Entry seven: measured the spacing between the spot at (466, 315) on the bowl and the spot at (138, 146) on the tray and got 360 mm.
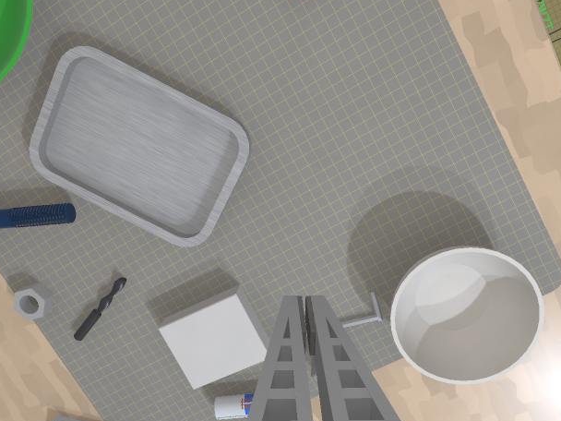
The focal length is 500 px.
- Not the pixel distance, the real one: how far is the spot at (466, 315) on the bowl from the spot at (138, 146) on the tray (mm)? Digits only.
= 360
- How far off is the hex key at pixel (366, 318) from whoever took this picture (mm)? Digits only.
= 500
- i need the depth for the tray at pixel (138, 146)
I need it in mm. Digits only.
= 480
